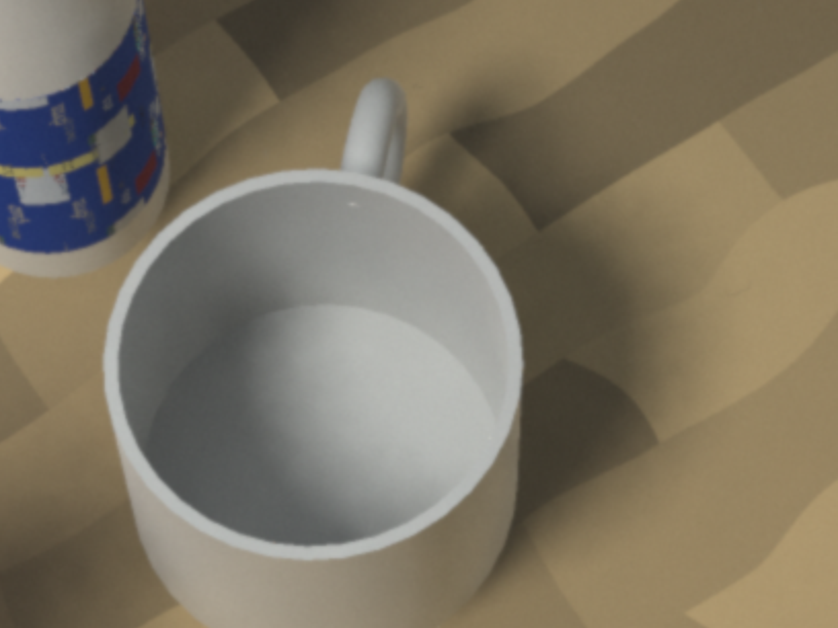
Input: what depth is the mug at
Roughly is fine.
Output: 36 inches
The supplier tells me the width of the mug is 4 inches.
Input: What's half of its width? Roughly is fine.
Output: 2 inches
